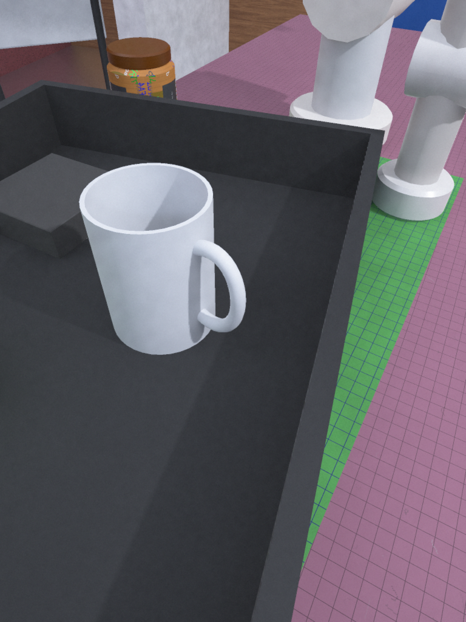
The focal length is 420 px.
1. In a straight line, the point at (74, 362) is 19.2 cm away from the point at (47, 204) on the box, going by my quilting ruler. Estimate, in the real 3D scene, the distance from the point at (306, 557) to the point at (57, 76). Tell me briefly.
416.5 cm
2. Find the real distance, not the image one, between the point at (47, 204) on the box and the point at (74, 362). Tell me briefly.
It comes to 19.2 cm.
